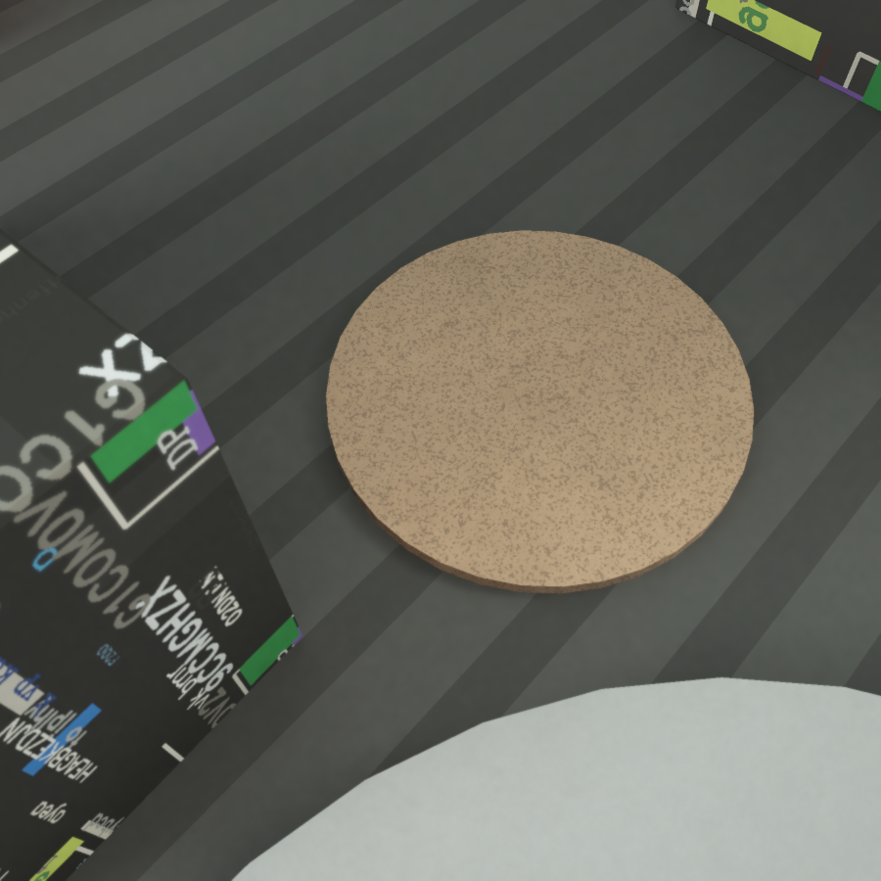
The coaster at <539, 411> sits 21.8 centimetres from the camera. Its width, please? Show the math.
Distance from the camera = 21.8 cm, as given
Edge pixels: (327, 404), (753, 419)
Apparent size = sqrt((753 - 327)^2 + (419 - 404)^2) = 426 px
Focal length ≈ 910 px
Actual size = distance from the camera * apparent size / focal length = 21.8 * 426 / 910 = 10.2 cm
